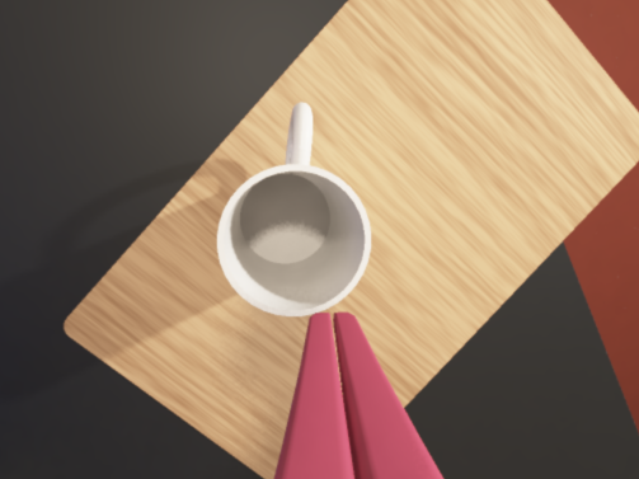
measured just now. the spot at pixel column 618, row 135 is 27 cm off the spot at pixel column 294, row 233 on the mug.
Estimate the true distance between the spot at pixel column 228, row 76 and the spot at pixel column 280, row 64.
It comes to 3.8 cm.
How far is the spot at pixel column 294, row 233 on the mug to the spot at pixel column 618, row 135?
I'll go with the given 27 cm.
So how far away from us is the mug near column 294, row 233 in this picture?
The camera is 27.1 cm from the mug near column 294, row 233.
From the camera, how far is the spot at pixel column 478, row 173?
28.8 cm from the camera.
